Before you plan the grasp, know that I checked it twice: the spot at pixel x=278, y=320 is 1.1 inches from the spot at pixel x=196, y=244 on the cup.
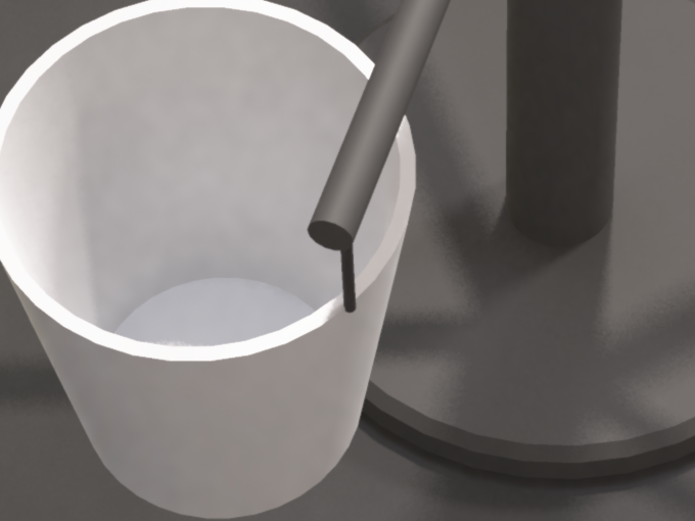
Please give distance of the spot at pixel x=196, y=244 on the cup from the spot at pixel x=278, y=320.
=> 1.1 inches.
